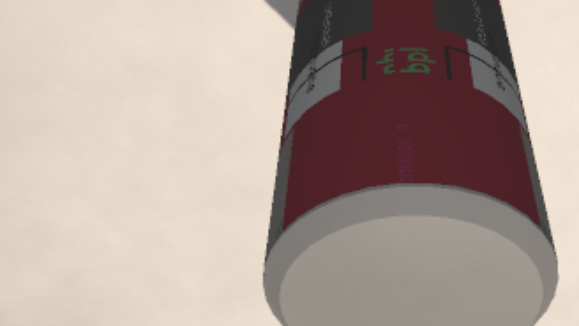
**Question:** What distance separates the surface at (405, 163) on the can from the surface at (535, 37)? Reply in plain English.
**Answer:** That's roughly 13 cm.

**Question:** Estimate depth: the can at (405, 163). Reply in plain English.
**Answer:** Around 15 cm.

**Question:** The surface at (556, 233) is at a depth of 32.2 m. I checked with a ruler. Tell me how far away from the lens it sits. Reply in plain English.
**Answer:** It looks closer to 32.2 cm, so I'd double-check that 32.2 m.

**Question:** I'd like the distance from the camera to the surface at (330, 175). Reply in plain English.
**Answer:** Somewhere near 15.6 cm.

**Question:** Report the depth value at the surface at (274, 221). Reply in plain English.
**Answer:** Its depth is about 16.8 cm.

